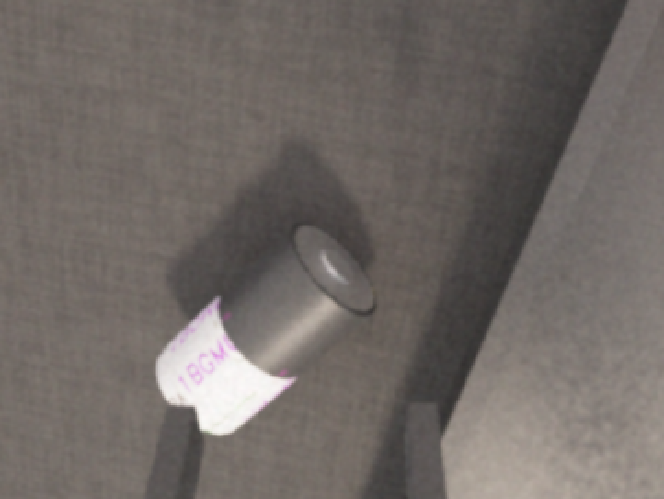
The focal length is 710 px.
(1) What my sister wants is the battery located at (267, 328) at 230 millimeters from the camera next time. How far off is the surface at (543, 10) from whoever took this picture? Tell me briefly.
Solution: Close to 181 millimeters.
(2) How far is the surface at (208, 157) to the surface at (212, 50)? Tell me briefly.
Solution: Close to 30 millimeters.
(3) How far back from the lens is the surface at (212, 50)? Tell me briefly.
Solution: The surface at (212, 50) sits about 204 millimeters away.
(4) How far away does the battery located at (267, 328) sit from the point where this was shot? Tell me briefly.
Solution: Looks like 189 millimeters.
